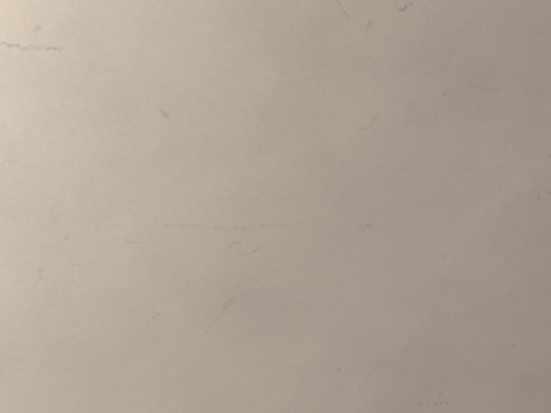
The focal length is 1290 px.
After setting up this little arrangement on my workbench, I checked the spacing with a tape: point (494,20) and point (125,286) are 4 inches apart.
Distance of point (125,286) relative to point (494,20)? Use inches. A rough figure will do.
4 inches
